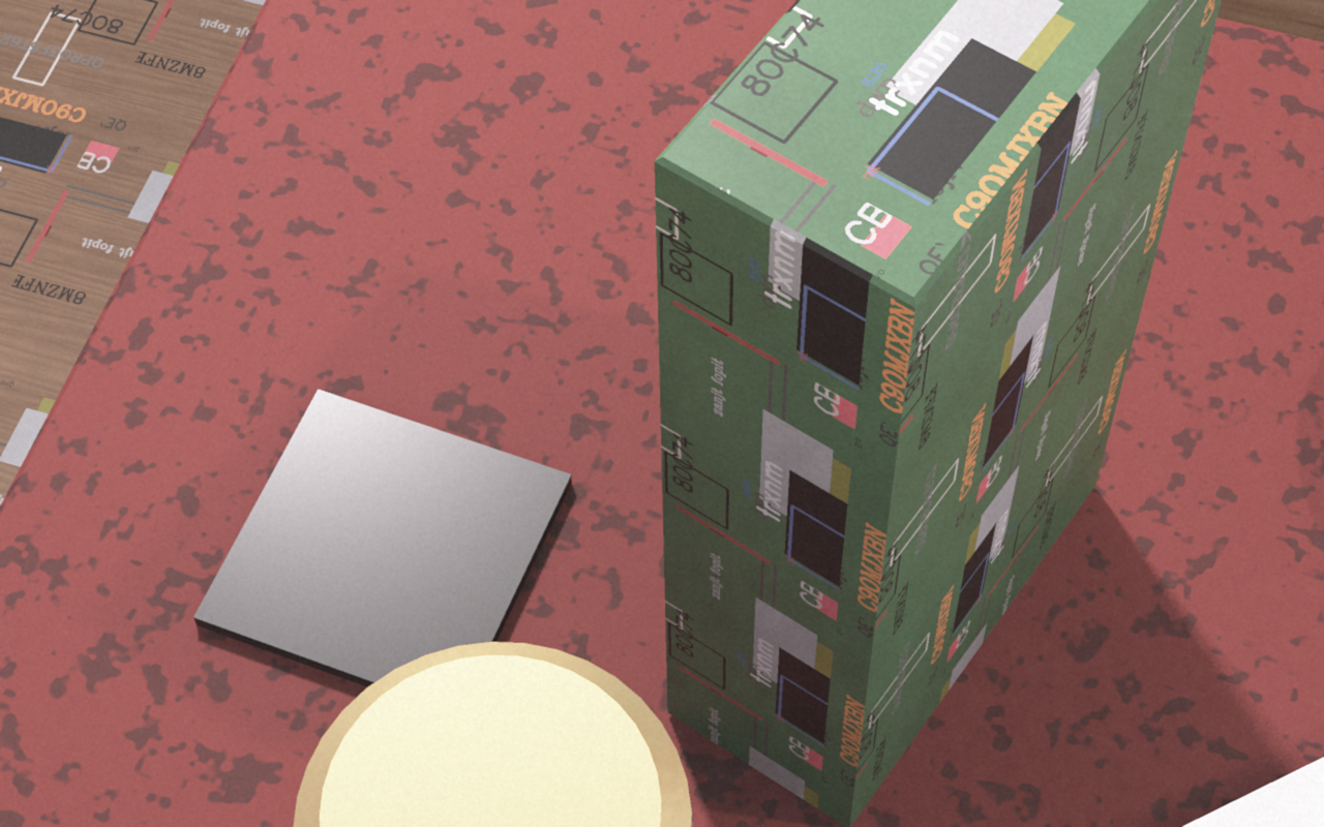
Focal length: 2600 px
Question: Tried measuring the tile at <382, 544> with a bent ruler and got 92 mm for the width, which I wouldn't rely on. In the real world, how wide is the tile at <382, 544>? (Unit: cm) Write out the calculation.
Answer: Depth ≈ 51.1 cm
Endpoints: (255, 503), (516, 597)
Size in pixels = √((516 - 255)² + (597 - 503)²) = 277 px
Physical size = depth × size in pixels / focal length = 51.1 × 277 / 2600 = 5.4 cm
